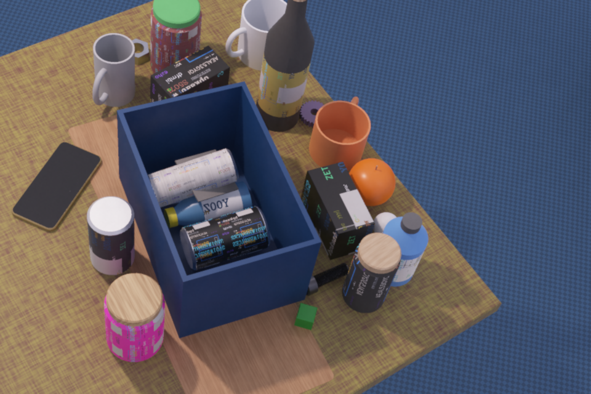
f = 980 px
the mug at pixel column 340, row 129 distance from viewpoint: 1.68 m
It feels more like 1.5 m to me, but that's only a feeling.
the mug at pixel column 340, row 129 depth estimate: 1.68 m
